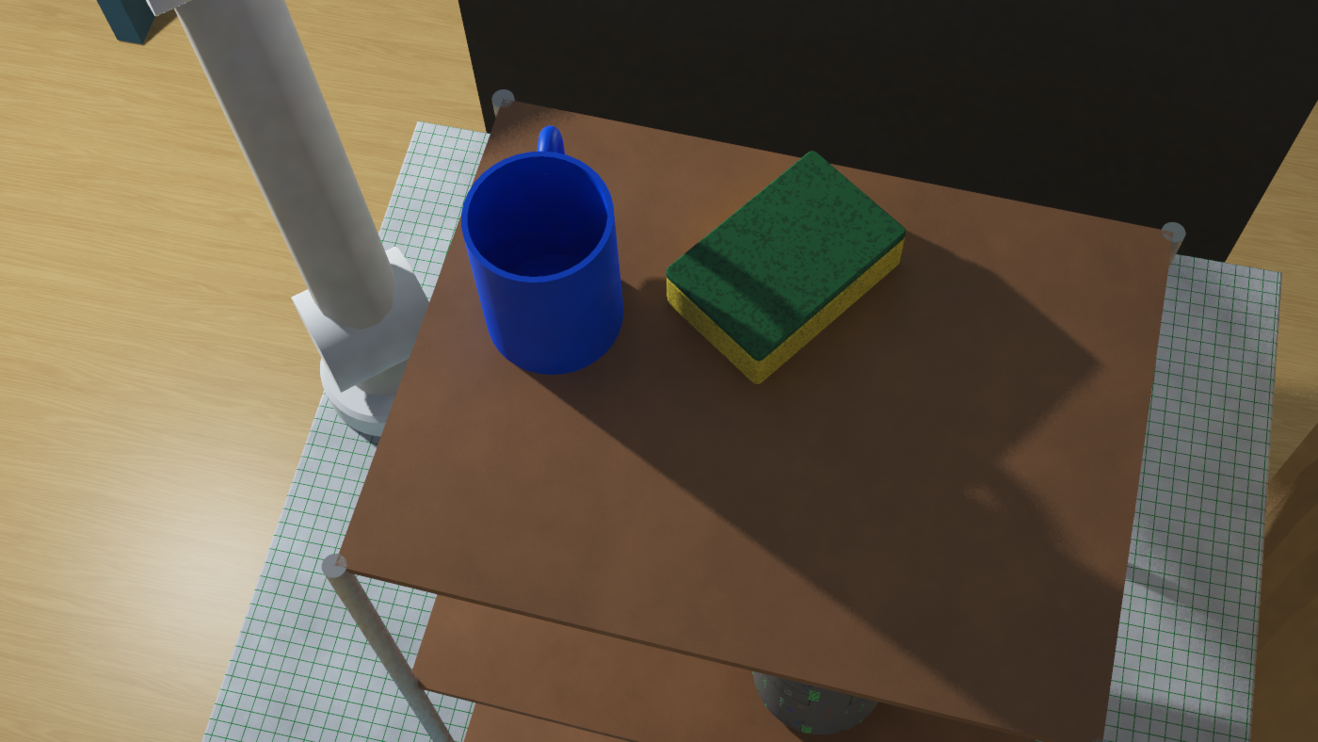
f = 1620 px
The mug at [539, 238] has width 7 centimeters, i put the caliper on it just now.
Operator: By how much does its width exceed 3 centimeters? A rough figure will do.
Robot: 4 centimeters
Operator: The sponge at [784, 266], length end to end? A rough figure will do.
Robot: 11 centimeters
